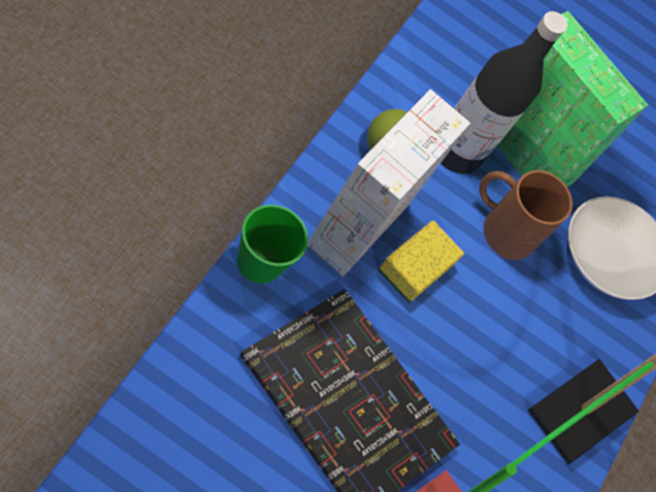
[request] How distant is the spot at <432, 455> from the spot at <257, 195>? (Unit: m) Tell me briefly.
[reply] Roughly 1.15m.
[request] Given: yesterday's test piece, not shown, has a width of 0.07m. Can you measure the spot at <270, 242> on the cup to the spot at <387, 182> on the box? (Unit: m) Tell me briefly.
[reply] Roughly 0.22m.
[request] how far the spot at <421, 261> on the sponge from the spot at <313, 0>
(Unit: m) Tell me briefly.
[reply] Somewhere around 1.37m.
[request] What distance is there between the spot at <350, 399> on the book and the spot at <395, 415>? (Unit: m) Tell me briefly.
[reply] Around 0.06m.
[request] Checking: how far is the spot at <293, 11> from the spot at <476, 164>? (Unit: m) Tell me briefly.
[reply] Roughly 1.21m.
